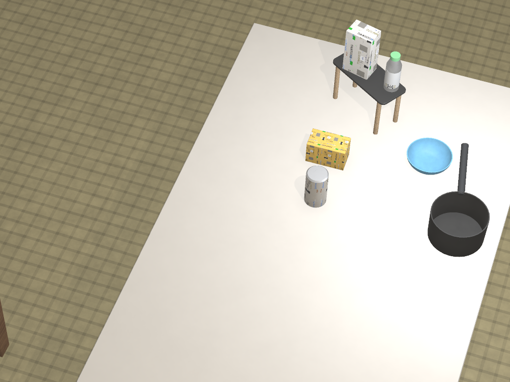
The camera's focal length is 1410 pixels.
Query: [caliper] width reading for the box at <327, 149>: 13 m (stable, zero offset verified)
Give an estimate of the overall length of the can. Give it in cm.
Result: 13 cm
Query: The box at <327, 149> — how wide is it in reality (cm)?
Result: About 13 cm, going by the photo. Is 13 m a typo?
